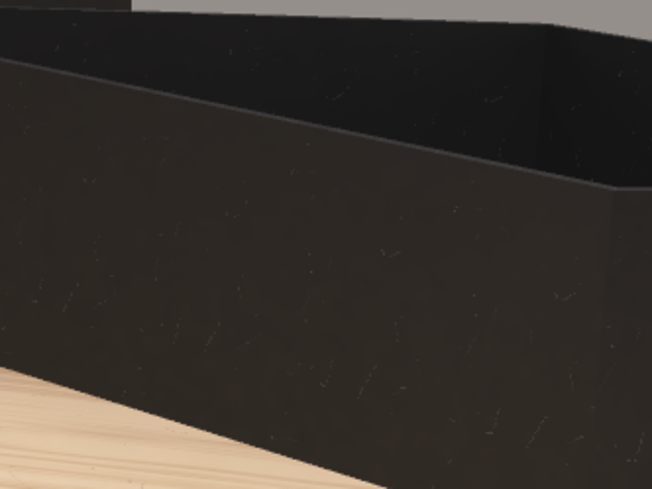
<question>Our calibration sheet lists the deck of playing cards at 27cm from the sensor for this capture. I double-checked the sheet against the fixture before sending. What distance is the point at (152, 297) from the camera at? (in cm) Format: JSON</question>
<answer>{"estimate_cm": 106}</answer>
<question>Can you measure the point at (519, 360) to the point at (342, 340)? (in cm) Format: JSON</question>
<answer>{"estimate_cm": 6.3}</answer>
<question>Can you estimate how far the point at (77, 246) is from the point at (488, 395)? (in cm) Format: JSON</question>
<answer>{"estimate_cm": 16.4}</answer>
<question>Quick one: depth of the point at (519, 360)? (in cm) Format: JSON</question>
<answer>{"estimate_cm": 94.7}</answer>
